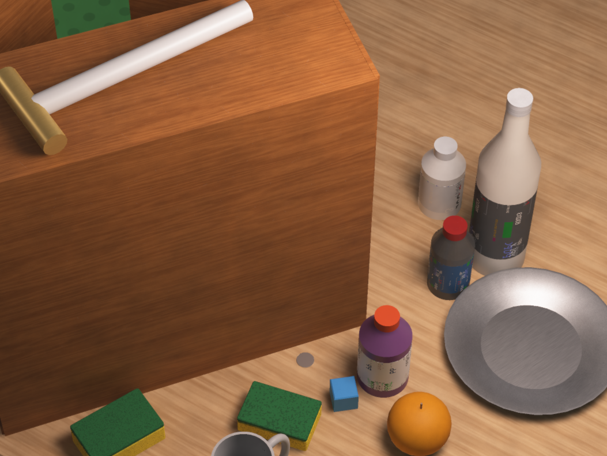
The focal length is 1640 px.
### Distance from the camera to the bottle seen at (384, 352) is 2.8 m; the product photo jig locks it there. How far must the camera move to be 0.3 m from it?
That would be 2.5 m.

